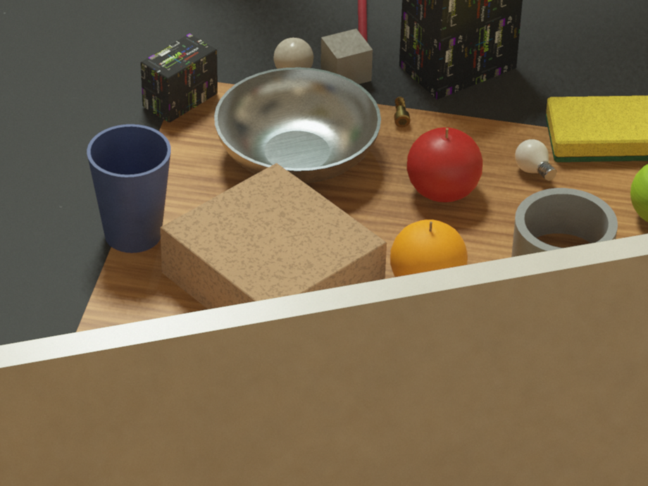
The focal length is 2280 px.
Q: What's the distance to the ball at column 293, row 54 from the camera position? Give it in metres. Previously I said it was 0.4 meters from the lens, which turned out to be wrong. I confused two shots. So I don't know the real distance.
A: about 2.27 meters
